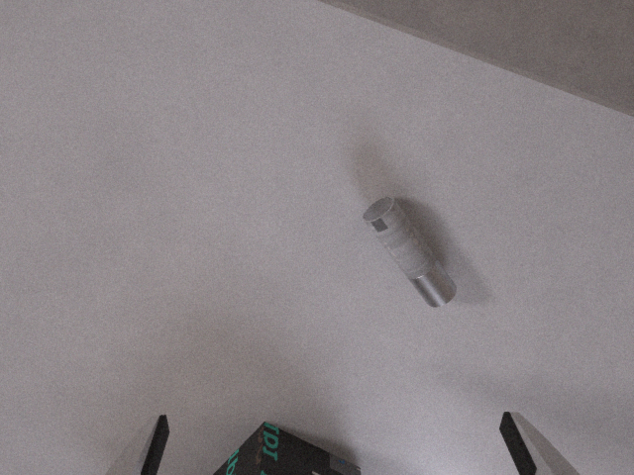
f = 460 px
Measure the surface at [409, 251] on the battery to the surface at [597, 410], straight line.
Roughly 15.3 centimeters.
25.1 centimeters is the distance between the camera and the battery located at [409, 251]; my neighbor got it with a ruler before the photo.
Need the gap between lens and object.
The depth is 25.1 centimeters.
